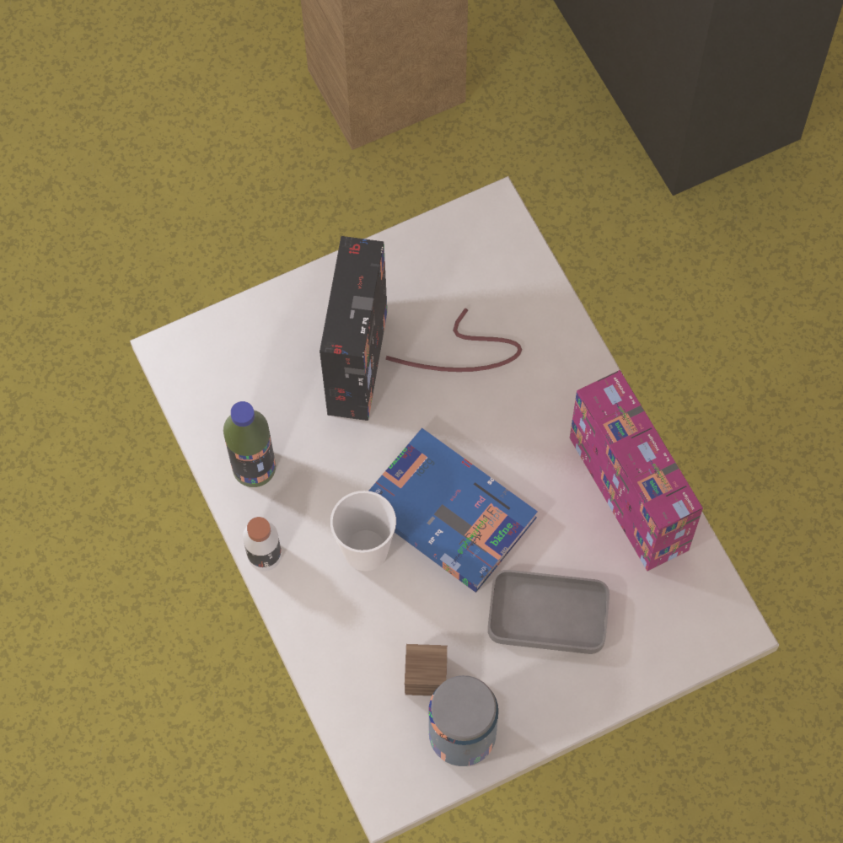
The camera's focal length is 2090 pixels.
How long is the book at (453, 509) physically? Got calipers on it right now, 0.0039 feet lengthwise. It looks closer to 0.7 feet, so I'd double-check that 0.0039 feet.
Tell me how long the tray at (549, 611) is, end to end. 0.5 feet
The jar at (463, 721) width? 0.3 feet
